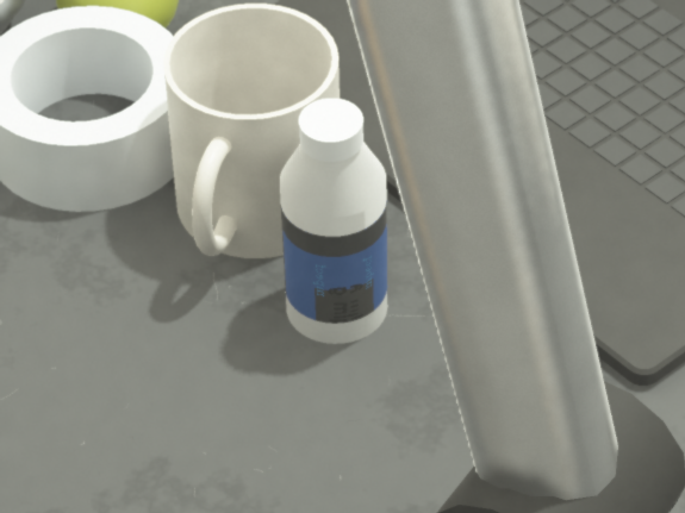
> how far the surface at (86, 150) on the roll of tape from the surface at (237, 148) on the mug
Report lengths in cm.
9 centimeters.
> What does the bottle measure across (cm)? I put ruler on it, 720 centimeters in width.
720 centimeters can't be right. It looks like about 5 centimeters.
